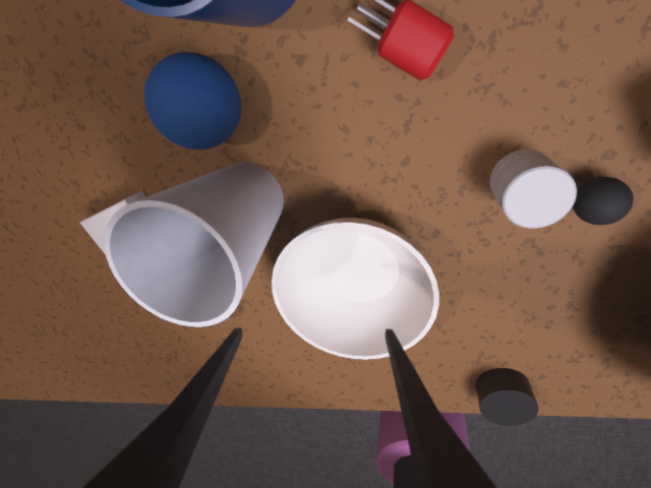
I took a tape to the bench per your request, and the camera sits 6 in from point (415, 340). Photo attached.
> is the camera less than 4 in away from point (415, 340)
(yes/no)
no
